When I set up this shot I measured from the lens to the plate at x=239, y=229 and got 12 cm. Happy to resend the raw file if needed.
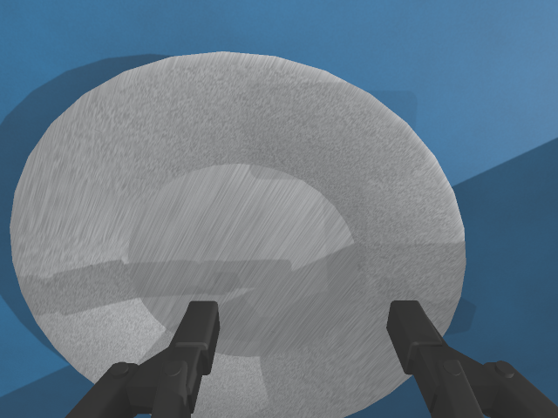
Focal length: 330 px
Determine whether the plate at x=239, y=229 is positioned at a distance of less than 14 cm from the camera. Yep
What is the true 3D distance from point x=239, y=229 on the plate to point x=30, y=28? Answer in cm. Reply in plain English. I get 9 cm.
